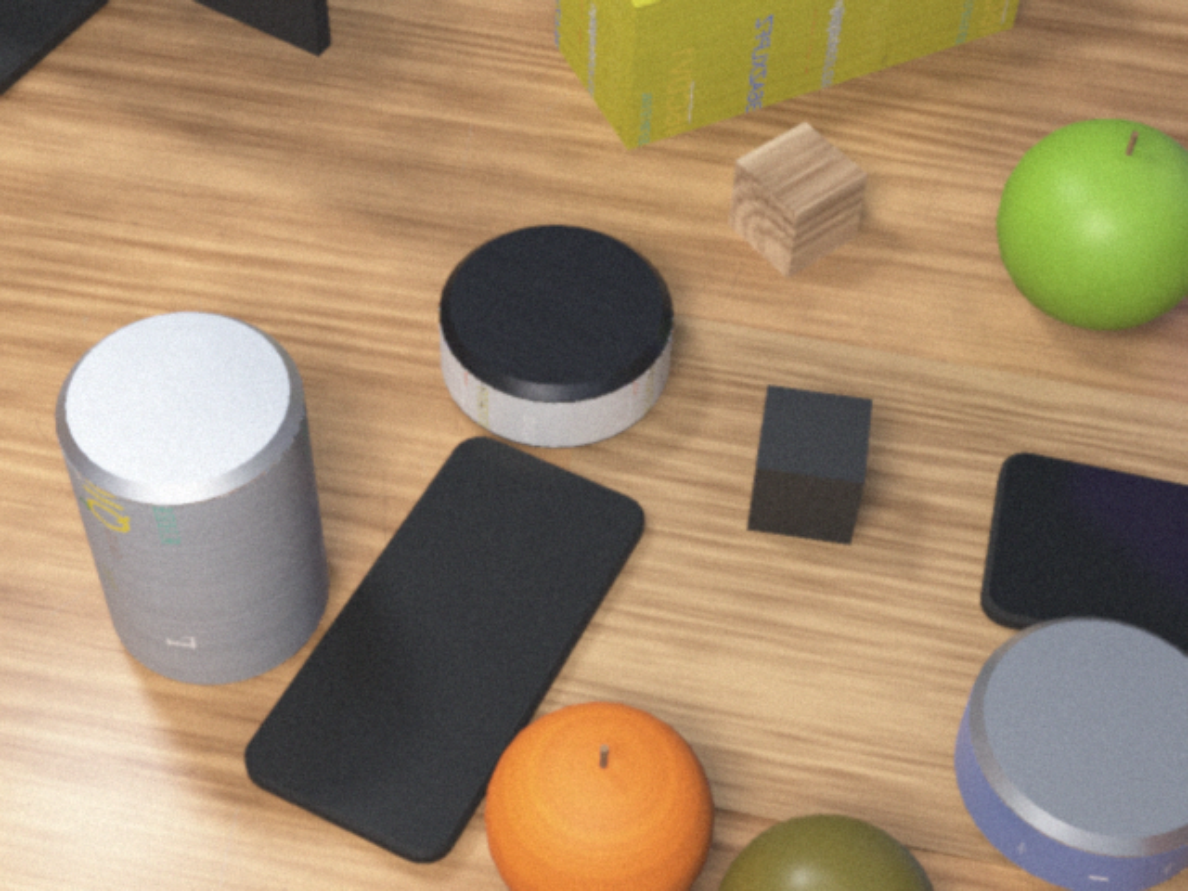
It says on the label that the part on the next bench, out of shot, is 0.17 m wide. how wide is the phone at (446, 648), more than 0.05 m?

yes

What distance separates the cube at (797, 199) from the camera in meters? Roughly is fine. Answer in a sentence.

Along the camera's viewing axis, the cube at (797, 199) is 0.77 m out.

